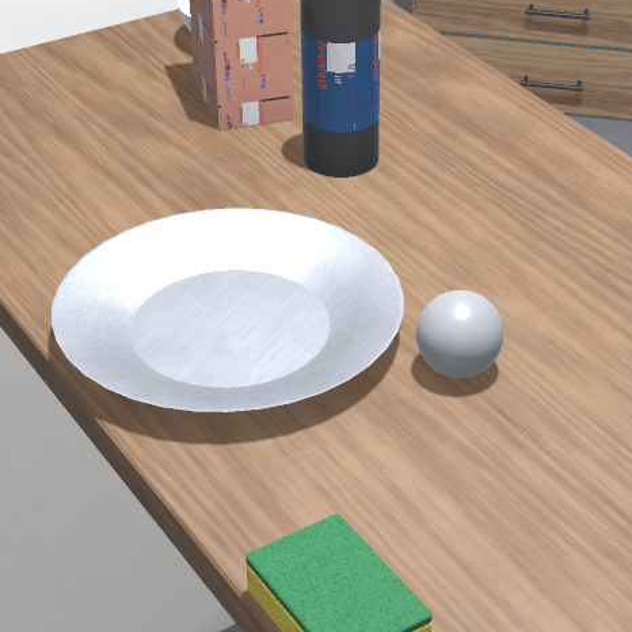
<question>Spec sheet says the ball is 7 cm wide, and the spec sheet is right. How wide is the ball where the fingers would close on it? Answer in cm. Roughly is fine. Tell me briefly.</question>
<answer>The true width of the ball is 7 cm.</answer>
